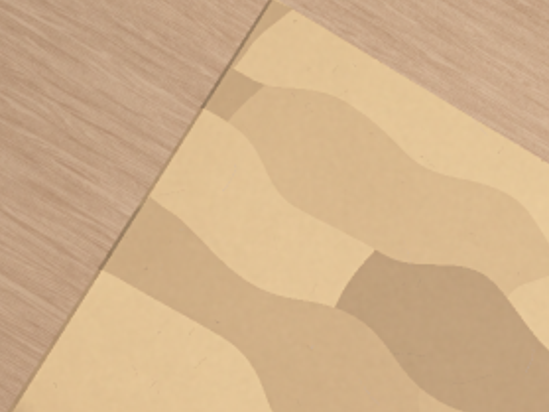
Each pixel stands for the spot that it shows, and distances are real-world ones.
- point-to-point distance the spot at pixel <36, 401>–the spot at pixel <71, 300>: 71.8 centimeters.
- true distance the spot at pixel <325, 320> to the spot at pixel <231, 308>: 4.5 centimeters.
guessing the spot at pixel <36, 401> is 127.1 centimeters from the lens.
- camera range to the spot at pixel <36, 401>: 30.3 centimeters.
